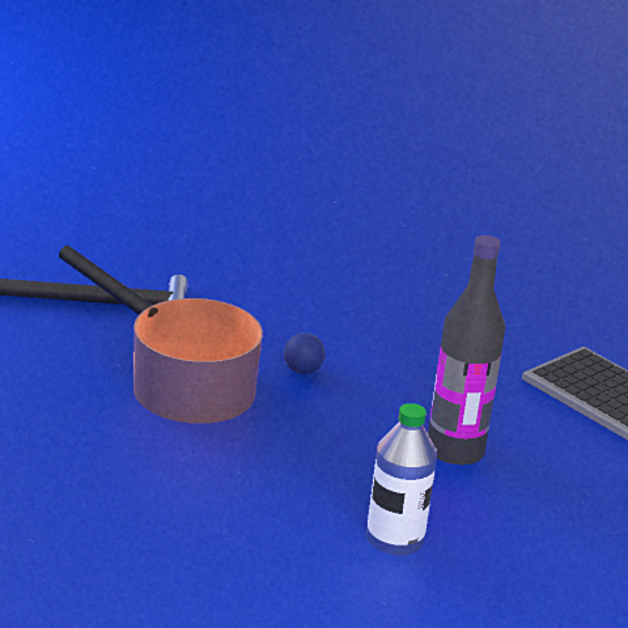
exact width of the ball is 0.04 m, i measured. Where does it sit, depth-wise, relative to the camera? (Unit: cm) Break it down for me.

True span = 4.0 cm (given)
Edge pixels: (290, 367), (319, 338)
Span in pixels = √((319 − 290)² + (367 − 338)²) = 41 px
Focal length ≈ 1700 px
Depth = focal length × true span / span in pixels = 1700 × 4.0 / 41 = 165.9 cm
